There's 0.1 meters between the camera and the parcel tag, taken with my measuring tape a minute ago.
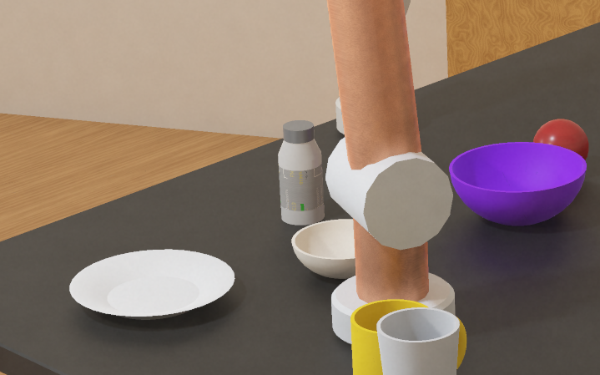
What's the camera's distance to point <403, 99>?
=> Around 2.27 meters.
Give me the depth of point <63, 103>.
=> 5.29 meters or so.
